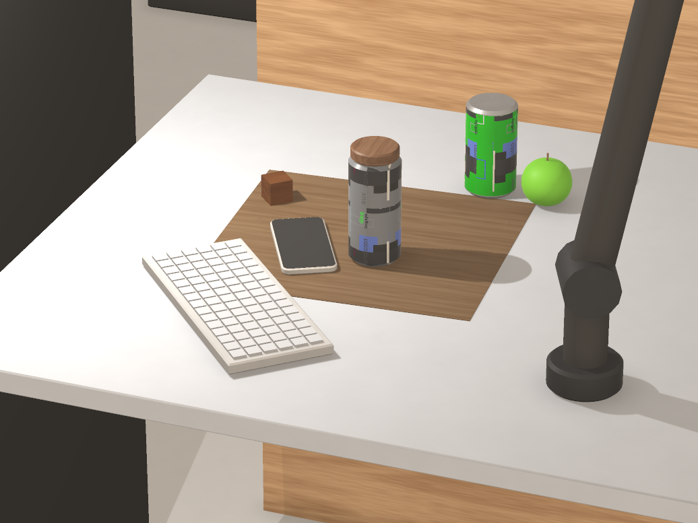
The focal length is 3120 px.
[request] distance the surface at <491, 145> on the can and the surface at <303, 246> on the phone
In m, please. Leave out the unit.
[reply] 0.29
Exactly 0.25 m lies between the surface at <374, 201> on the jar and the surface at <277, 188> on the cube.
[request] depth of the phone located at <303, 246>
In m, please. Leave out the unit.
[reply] 4.2
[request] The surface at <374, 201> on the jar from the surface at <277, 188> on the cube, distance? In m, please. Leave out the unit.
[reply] 0.25
